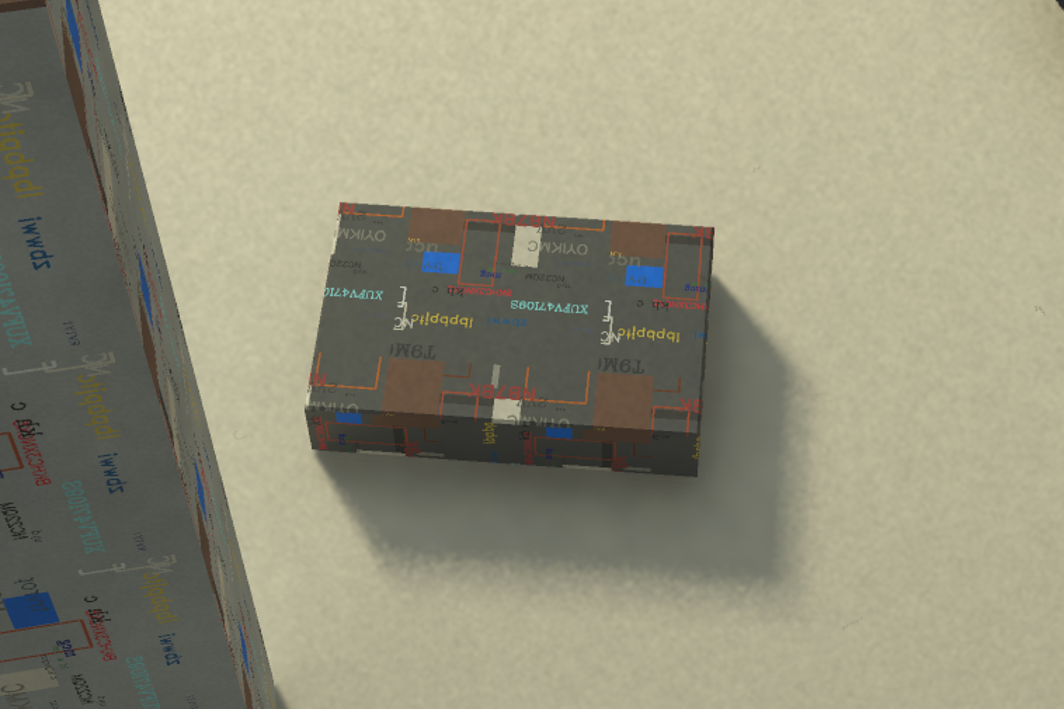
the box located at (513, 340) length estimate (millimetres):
99
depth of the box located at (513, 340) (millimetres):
652
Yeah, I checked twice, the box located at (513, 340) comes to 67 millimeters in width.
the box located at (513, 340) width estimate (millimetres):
67
